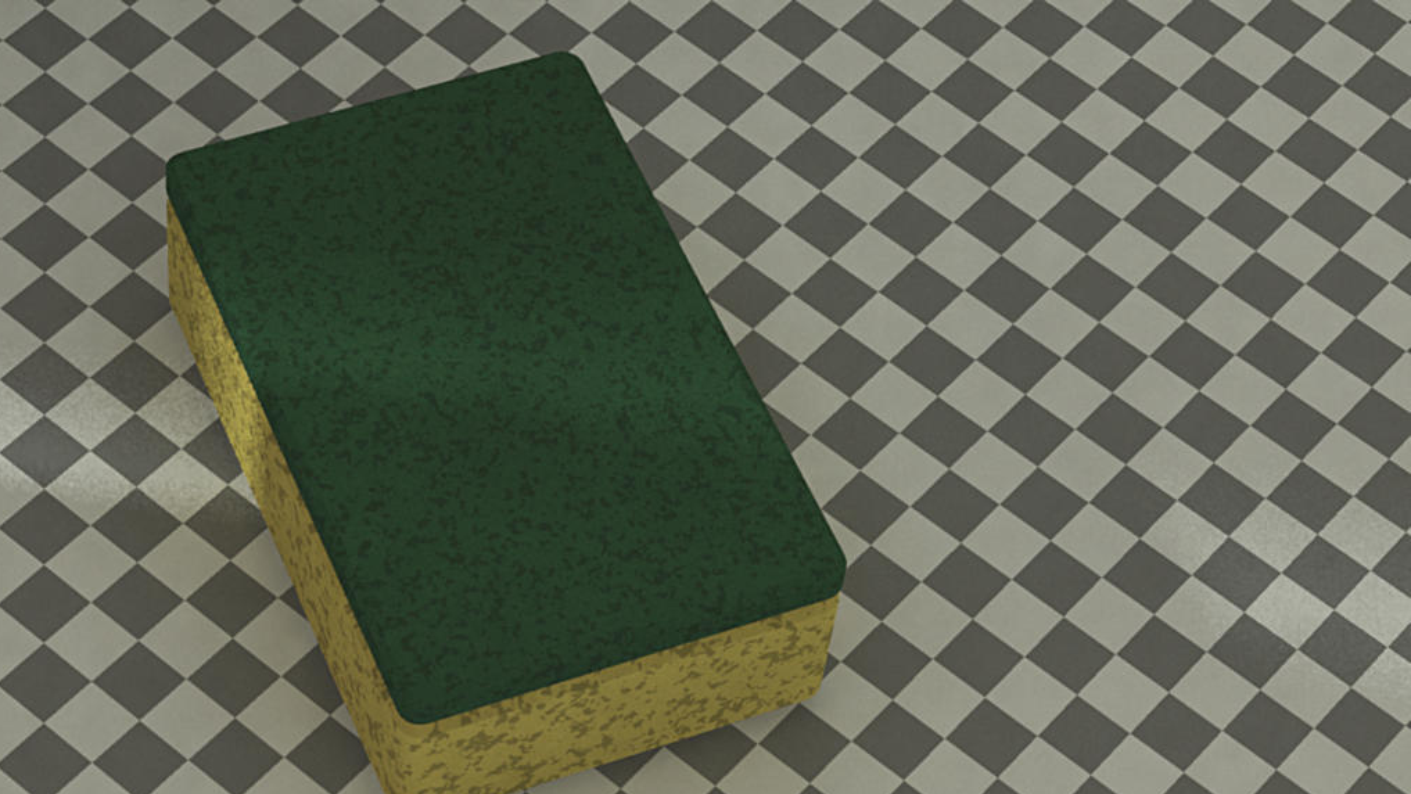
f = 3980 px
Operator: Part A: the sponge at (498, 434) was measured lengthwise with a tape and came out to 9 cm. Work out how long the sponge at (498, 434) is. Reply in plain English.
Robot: The span of the sponge at (498, 434) along its longest direction is 9 cm.
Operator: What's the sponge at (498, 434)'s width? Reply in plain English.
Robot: Measured across, the sponge at (498, 434) comes to 6.1 cm.
